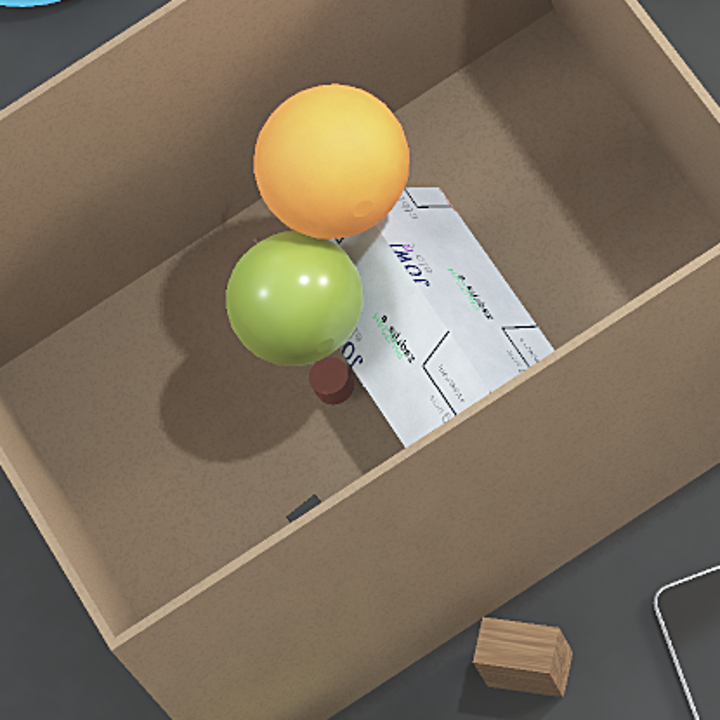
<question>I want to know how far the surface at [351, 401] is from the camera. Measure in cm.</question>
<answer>~203 centimetres</answer>
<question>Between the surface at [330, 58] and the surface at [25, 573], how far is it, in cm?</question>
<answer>~34 centimetres</answer>
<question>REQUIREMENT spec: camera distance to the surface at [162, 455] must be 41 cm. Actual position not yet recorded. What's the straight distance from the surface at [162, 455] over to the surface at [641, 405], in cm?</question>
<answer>~32 centimetres</answer>
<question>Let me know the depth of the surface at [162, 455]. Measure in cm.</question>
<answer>~204 centimetres</answer>
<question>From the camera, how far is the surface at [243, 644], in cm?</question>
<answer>~183 centimetres</answer>
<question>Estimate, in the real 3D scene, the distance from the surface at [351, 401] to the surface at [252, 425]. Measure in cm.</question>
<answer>~6 centimetres</answer>
